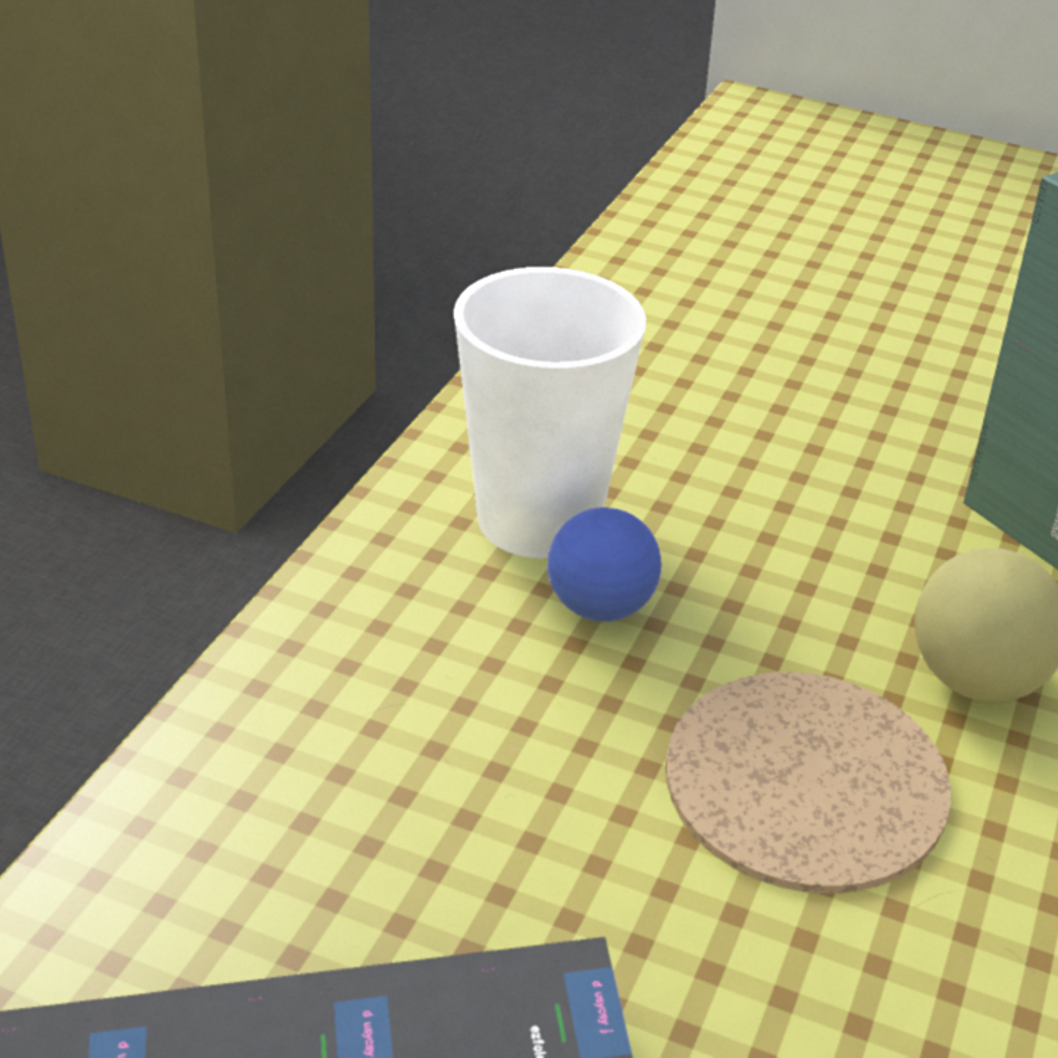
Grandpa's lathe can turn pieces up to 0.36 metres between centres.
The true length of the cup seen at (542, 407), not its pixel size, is 0.1 metres.
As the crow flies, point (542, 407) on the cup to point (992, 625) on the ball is 0.18 metres.
